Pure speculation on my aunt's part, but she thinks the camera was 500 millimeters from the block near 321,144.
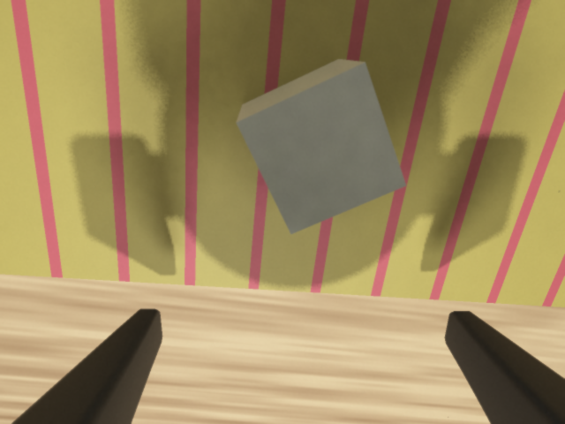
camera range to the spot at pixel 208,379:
154 millimeters
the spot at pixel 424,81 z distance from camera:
113 millimeters
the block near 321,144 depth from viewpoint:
88 millimeters
